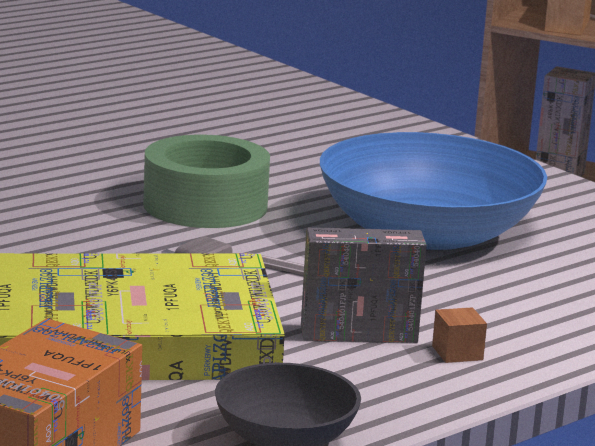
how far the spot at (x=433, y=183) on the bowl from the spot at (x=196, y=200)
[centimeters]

About 22.6 centimeters.

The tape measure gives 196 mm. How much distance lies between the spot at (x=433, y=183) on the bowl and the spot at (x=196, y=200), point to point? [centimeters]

19.6 centimeters.

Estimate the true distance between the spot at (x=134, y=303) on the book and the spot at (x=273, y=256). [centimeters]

About 18.7 centimeters.

